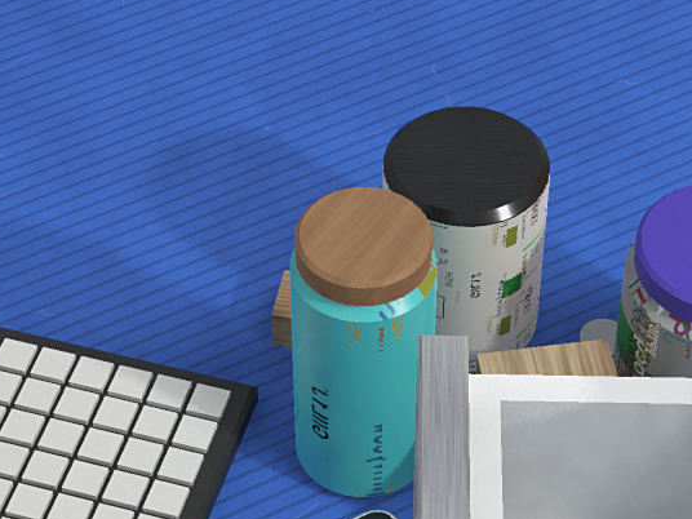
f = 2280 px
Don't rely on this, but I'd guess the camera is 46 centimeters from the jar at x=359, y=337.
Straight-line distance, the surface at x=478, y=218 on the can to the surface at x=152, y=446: 18 centimeters.
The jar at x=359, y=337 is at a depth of 93 centimeters.
